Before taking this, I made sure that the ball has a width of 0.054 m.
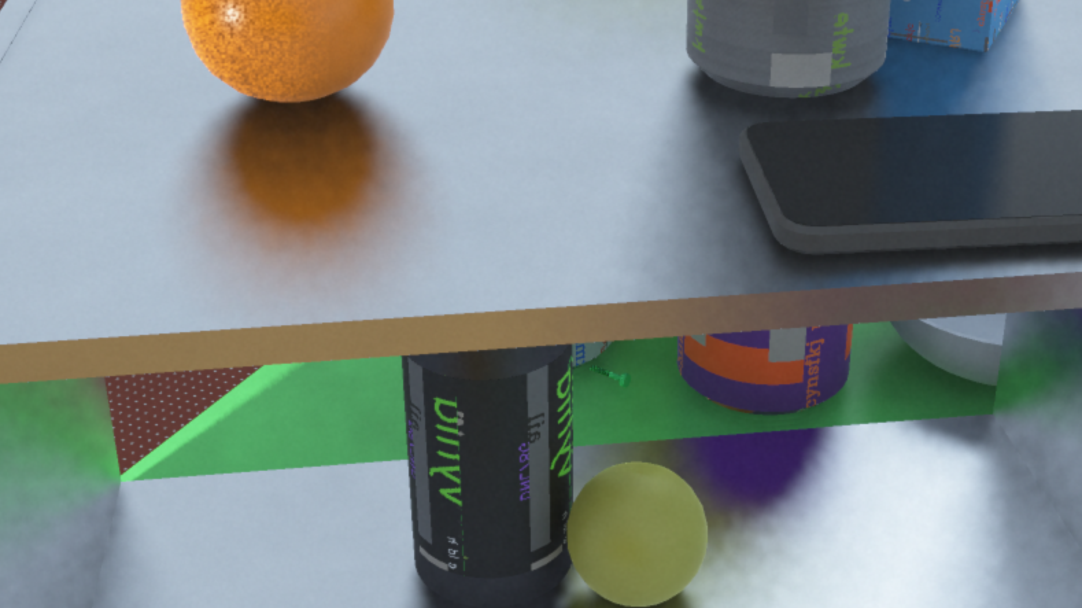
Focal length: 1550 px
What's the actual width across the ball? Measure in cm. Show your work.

Real span: about 5.4 cm, as given
There's nothing to calculate: the width is 5.4 cm.
